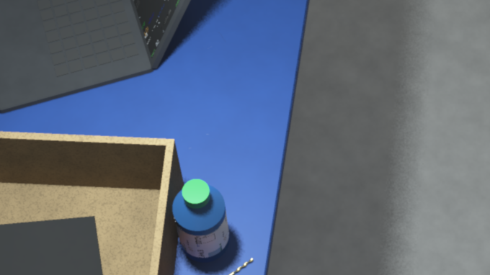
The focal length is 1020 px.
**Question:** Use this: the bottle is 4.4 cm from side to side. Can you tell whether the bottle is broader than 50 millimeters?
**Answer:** nope

